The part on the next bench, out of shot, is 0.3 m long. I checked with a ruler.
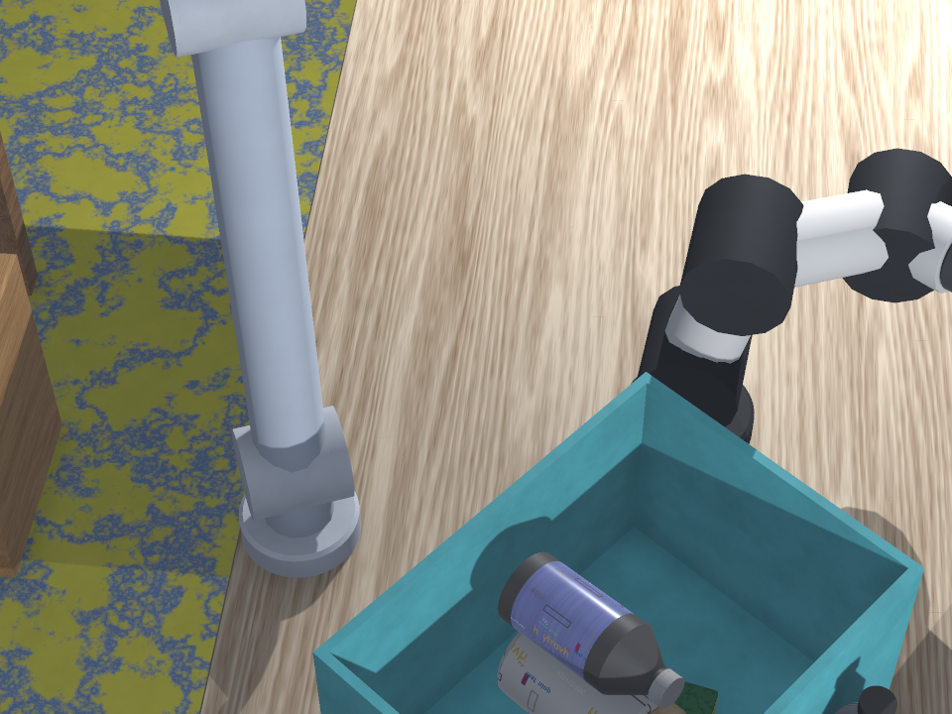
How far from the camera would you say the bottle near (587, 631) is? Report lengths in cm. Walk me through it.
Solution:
Real size ≈ 17.0 cm
Edges: (511, 574), (677, 698)
Size in the image = sqrt((677 - 511)^2 + (698 - 574)^2) = 207 px
Focal length ≈ 2000 px
Depth = focal length * real size / size in the image = 2000 * 17.0 / 207 = 164.3 cm
